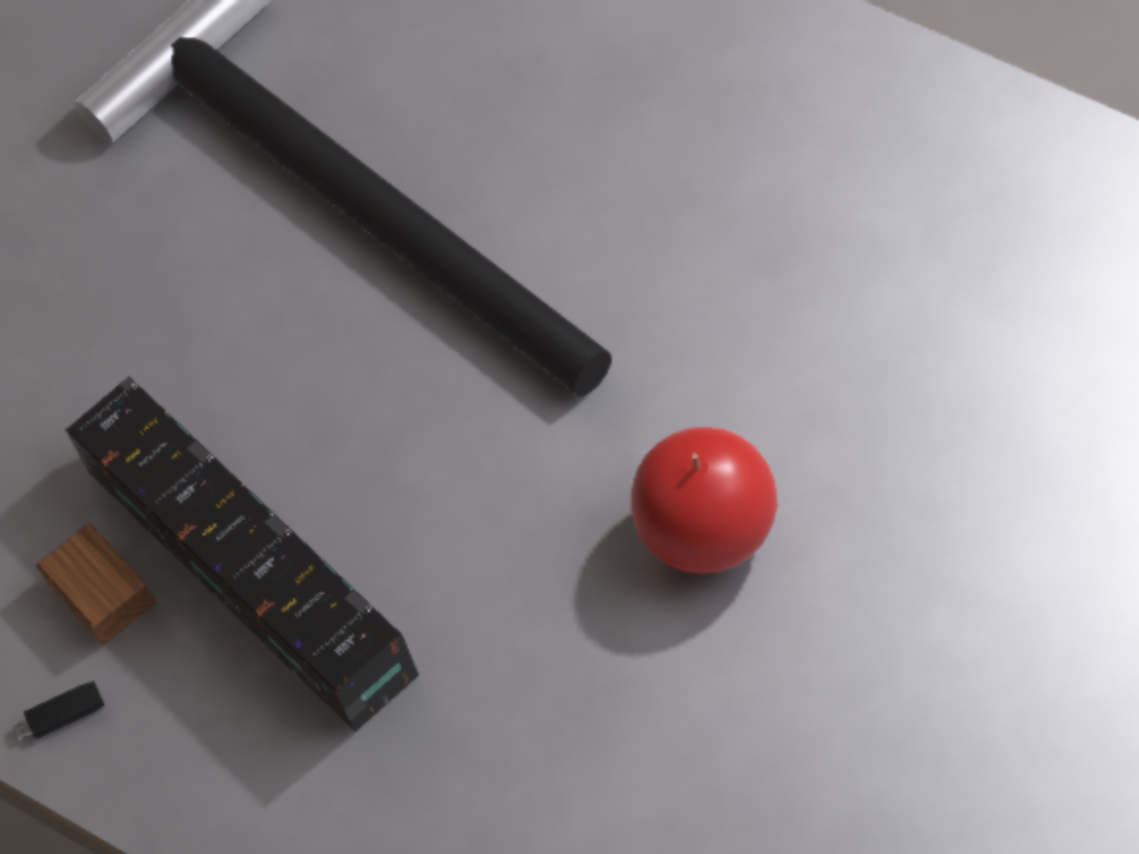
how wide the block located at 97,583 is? 0.03 m
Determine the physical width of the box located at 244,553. 0.04 m
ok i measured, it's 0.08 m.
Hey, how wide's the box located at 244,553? 0.08 m
